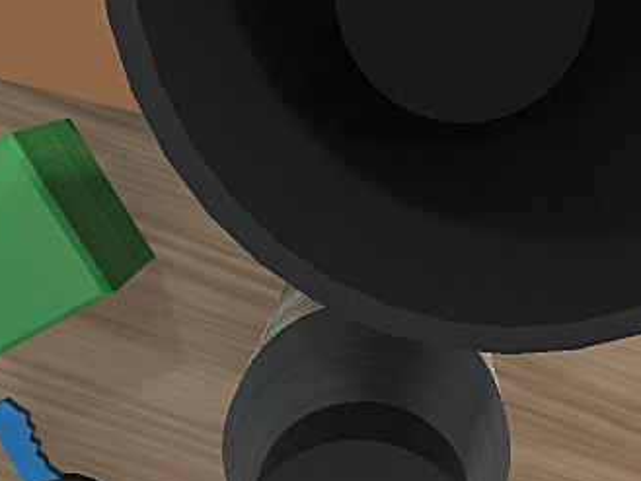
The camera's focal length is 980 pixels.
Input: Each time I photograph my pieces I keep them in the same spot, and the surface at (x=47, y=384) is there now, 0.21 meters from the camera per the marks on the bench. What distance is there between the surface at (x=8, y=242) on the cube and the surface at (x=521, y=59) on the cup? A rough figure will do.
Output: 0.1 meters.
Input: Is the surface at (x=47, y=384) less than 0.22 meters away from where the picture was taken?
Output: Yes.
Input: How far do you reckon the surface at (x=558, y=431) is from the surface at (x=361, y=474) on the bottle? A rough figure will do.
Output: 0.1 meters.
